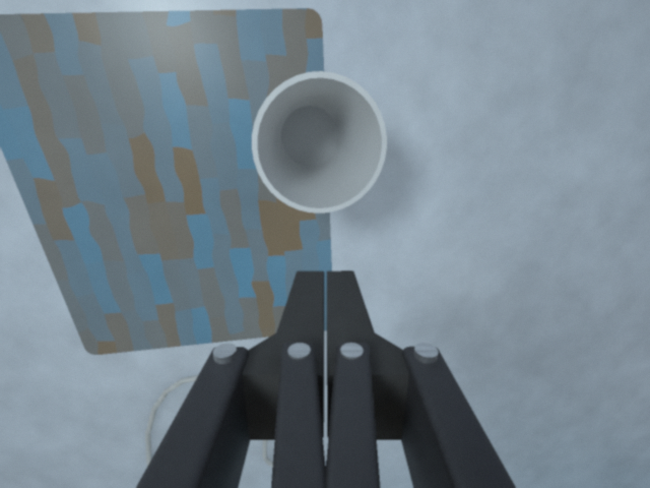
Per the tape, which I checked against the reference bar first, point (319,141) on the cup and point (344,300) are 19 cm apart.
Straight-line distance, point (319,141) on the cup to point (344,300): 19 cm.
